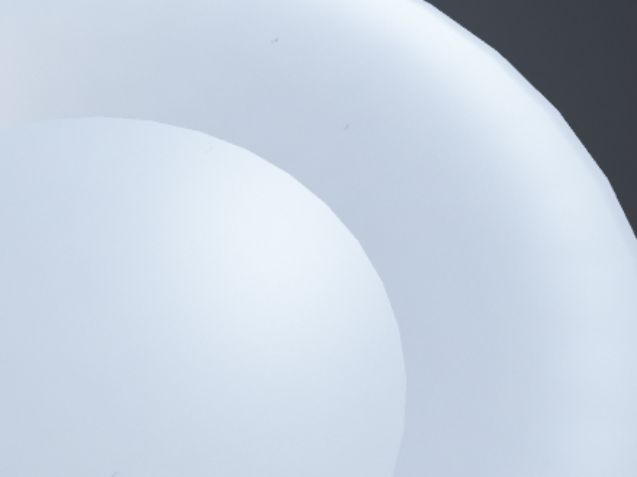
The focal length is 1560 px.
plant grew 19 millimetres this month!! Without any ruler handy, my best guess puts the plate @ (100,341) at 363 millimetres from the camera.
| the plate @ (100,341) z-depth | 320 millimetres |
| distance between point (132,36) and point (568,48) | 104 millimetres |
